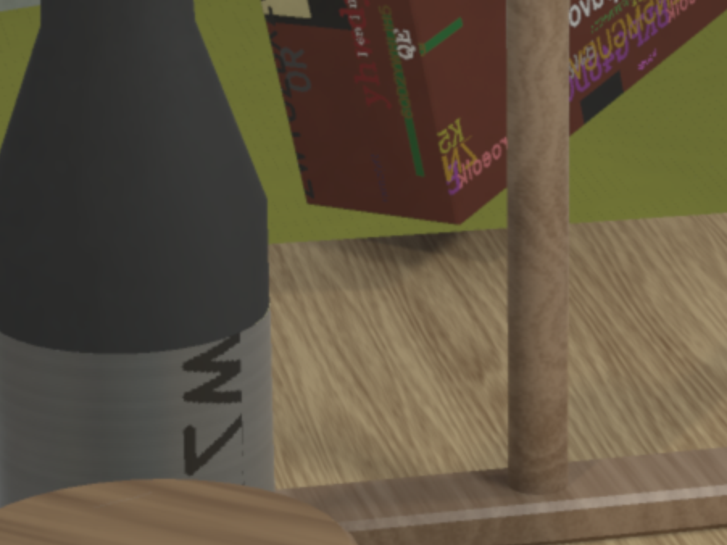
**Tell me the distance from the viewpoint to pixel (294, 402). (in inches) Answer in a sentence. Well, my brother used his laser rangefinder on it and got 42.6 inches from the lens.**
I'll go with the given 42.6 inches.

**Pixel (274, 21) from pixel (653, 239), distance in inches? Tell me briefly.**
5.7 inches

